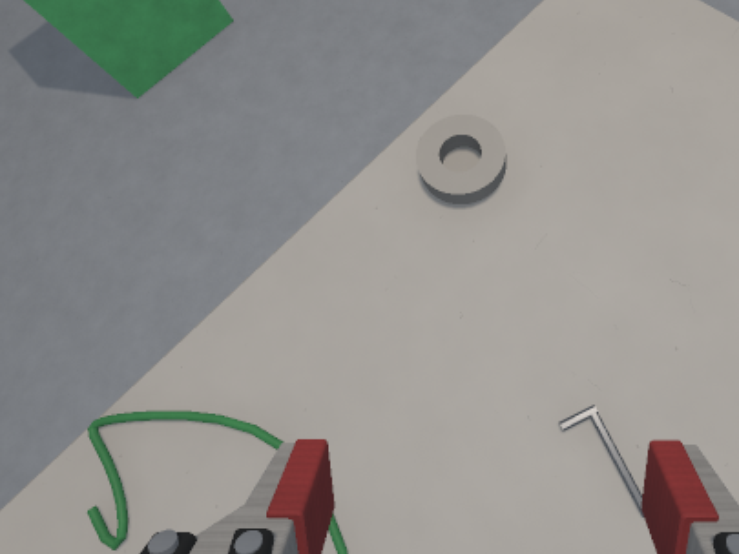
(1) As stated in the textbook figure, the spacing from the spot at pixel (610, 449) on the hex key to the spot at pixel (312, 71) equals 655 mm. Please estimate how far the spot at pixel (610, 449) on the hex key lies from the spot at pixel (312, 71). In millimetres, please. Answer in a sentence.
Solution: No need to estimate: it's 655 mm.
